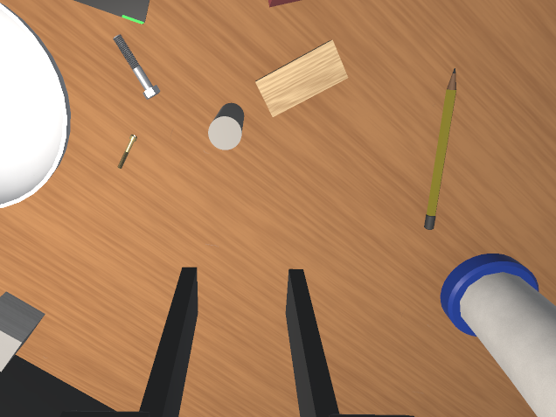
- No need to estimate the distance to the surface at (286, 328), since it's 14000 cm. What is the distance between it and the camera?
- Roughly 42.9 cm. The 14000 cm figure must have the wrong number or unit.
